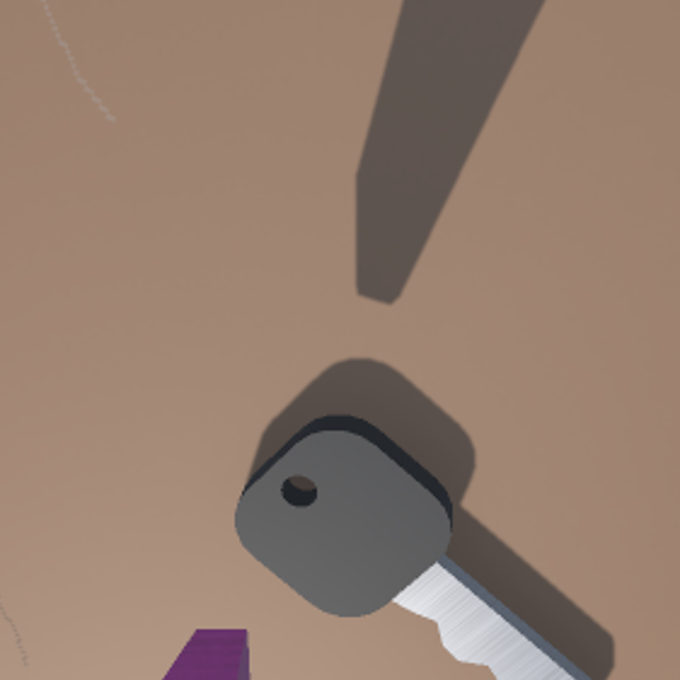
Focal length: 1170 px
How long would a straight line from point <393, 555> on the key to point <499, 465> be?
I get 0.015 m.

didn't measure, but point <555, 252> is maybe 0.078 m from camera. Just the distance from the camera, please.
It's about 0.116 m away.

